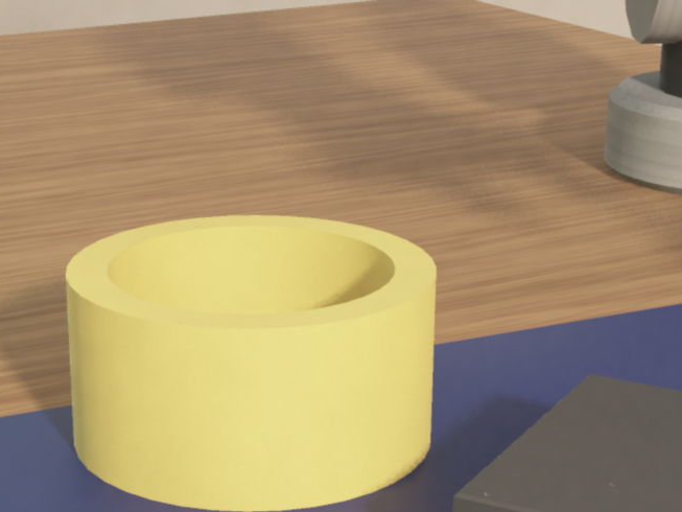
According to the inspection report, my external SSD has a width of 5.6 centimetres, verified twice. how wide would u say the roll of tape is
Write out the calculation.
Depth ≈ 44.8 cm
Edges: (70, 363), (432, 363)
Span in pixels = 432 − 70 = 362 px
Focal length ≈ 1730 px
True span = depth × span in pixels / focal length = 44.8 × 362 / 1730 = 9.4 cm
